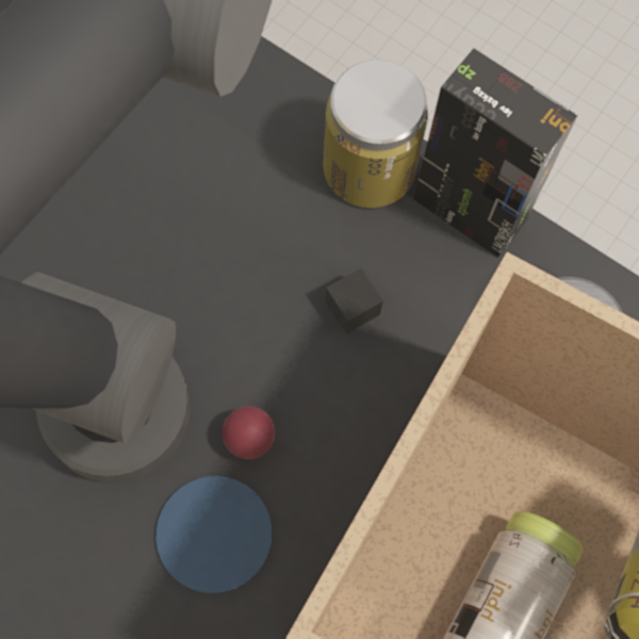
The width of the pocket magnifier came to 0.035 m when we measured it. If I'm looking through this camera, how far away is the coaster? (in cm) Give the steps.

True size: about 8.5 cm
Edge pixels: (157, 534), (271, 534)
Size in the image = 271 - 157 = 114 px
Focal length: about 1080 px
Distance = focal length * true size / size in the image = 1080 * 8.5 / 114 = 80.5 cm
